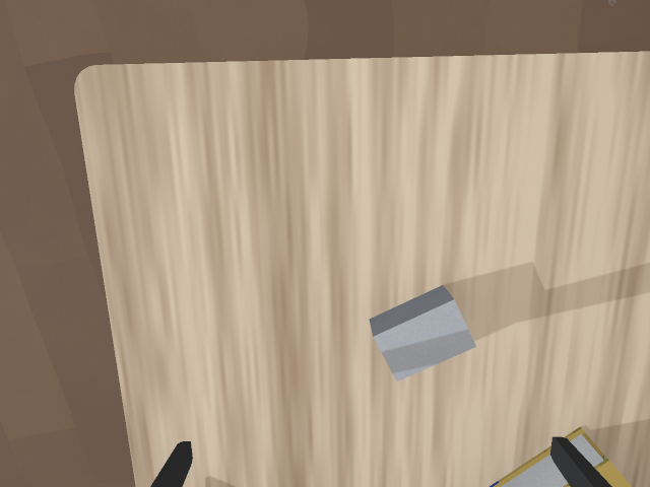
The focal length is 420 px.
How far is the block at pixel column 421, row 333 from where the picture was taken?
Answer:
138 millimetres.
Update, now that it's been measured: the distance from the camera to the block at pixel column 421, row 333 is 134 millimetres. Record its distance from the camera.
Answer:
134 millimetres.
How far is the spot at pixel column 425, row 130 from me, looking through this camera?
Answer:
132 millimetres.
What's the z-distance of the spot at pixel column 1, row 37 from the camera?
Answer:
127 millimetres.
